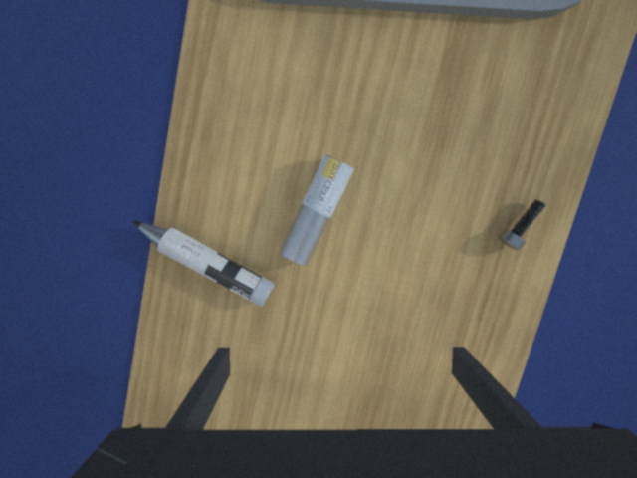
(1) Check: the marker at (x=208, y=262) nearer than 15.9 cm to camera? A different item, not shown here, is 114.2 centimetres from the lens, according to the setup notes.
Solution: No
